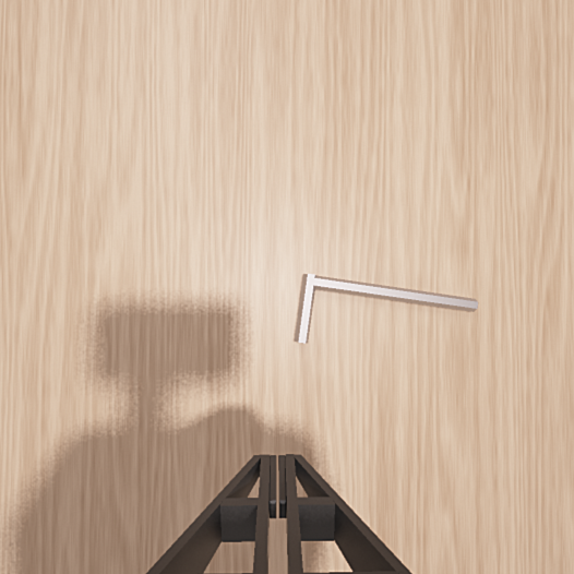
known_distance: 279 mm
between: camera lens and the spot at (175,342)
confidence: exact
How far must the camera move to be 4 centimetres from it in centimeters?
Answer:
23.9 centimetres
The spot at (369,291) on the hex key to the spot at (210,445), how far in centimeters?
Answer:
14.4 centimetres
